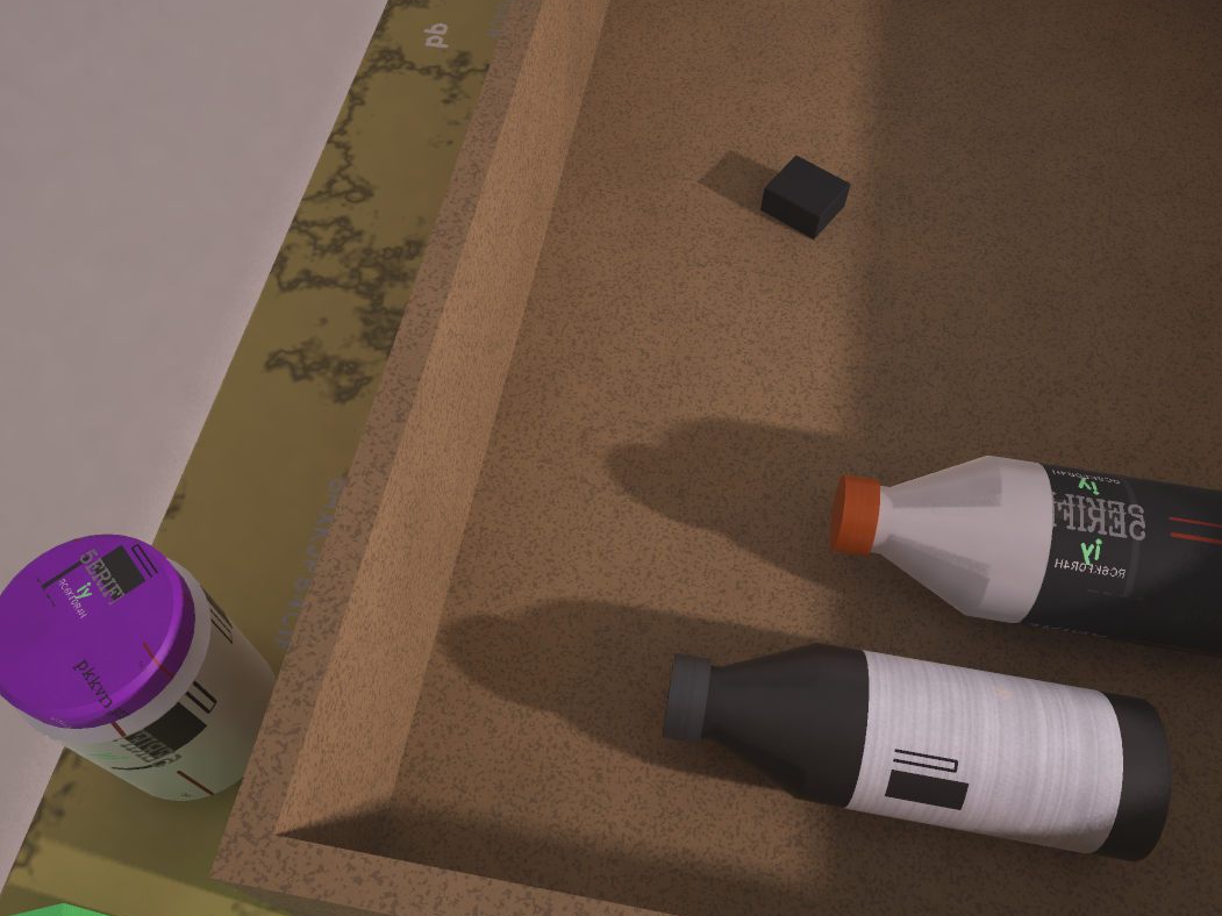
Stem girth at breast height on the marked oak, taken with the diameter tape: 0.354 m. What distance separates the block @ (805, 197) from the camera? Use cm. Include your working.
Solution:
Actual size: about 3.5 cm
Edge pixels: (773, 179), (836, 214)
Apparent size = sqrt((836 - 773)^2 + (214 - 179)^2) = 72 px
Focal length: about 1040 px
Distance from the camera = focal length * actual size / apparent size = 1040 * 3.5 / 72 = 50.6 cm
